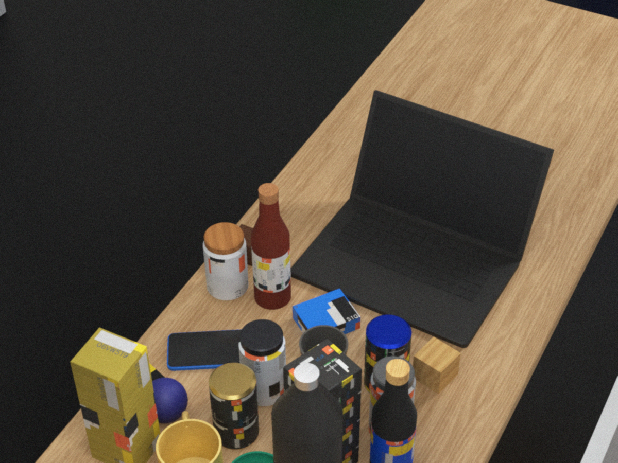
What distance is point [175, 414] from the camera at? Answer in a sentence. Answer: The camera is 5.4 feet from point [175, 414].
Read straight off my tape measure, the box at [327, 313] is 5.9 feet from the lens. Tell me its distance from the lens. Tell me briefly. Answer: 5.9 feet from the camera.
